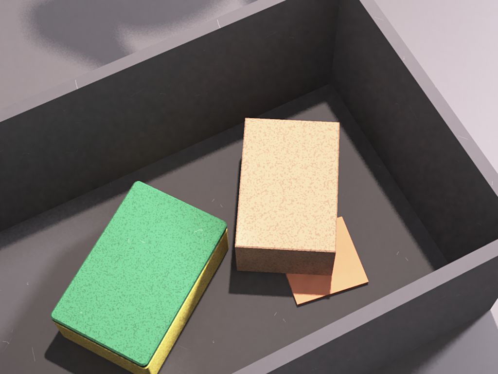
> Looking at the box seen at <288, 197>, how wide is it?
60 millimetres.
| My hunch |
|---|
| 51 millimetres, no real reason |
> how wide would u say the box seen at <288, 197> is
60 millimetres.
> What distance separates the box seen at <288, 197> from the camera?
563 millimetres.
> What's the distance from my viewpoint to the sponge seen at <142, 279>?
548 millimetres.
